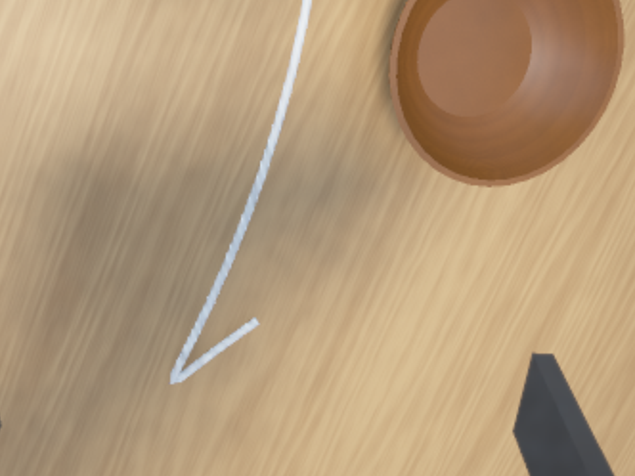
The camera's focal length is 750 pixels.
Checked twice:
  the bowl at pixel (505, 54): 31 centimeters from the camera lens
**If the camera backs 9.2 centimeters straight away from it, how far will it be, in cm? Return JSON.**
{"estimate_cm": 40.2}

